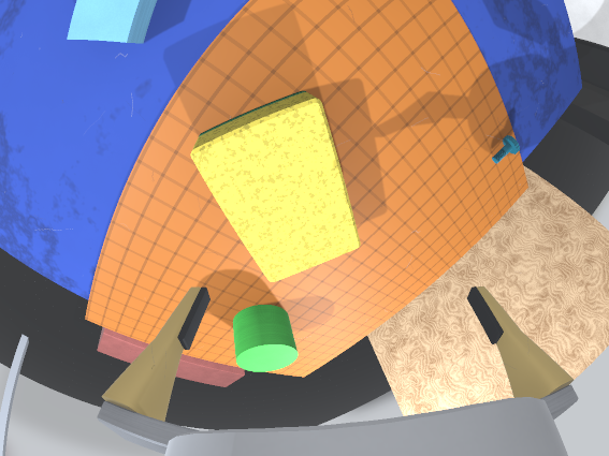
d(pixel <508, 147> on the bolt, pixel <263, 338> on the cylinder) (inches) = 11.3
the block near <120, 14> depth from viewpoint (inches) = 3
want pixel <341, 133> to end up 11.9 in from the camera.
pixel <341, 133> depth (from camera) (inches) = 6.6
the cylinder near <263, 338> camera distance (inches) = 8.7
